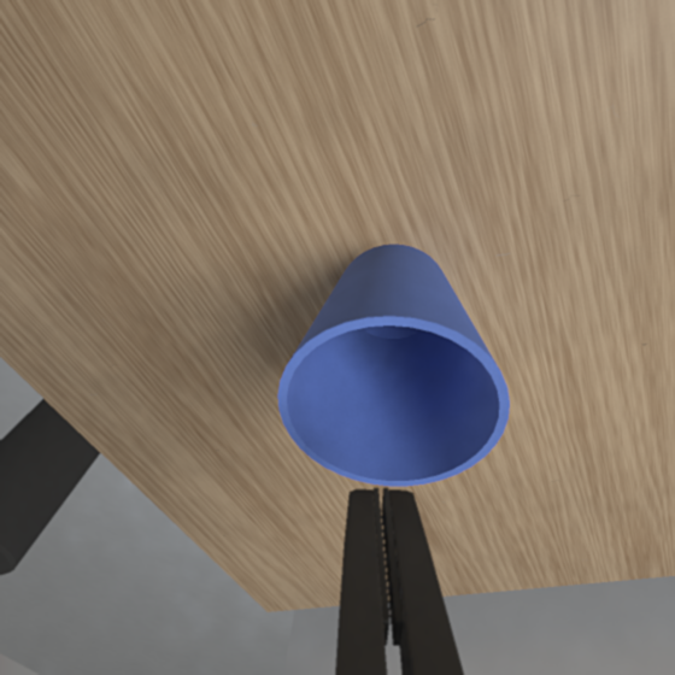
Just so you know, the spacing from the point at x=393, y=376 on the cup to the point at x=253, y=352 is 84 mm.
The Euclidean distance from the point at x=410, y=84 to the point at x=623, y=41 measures 71 mm.
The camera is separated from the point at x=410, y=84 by 156 mm.
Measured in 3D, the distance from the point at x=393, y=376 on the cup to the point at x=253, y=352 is 84 mm.
